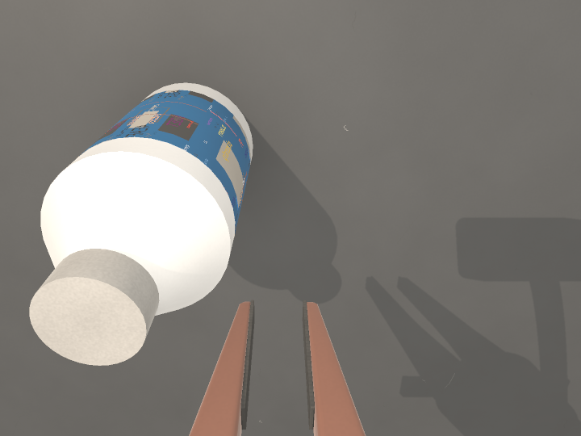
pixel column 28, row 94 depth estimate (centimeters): 22.9
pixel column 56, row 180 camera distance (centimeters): 14.5
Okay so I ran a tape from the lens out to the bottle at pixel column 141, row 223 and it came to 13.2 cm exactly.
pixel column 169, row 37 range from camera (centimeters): 21.4
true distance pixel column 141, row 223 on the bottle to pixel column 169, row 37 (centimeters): 11.9
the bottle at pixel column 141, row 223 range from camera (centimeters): 13.2
